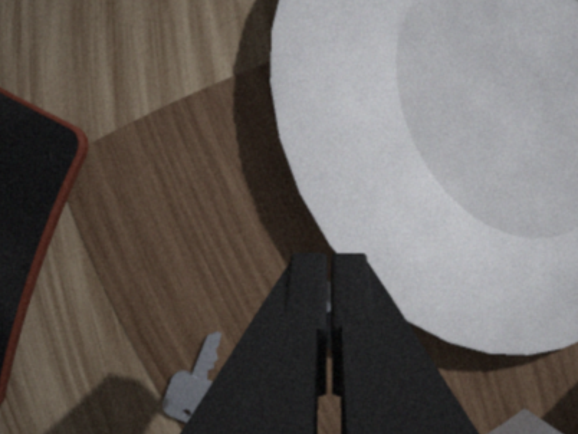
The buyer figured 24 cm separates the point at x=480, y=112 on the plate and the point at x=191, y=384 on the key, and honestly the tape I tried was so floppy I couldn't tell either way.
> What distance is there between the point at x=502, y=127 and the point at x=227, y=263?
13.8 cm
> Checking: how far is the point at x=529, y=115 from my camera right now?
17.9 cm
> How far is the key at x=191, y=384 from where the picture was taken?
16.9 cm
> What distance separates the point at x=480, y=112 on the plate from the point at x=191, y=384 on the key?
17.6 cm
